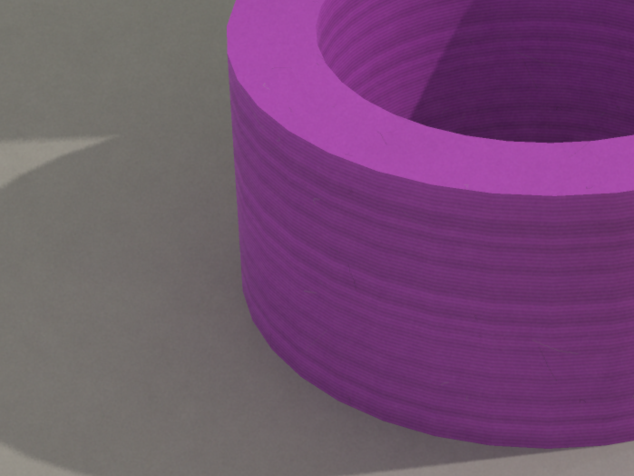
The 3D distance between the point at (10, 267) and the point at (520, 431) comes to 10.4 centimetres.
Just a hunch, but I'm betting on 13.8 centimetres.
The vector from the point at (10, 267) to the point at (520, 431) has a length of 10.4 centimetres.
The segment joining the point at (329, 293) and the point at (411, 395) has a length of 2.1 centimetres.
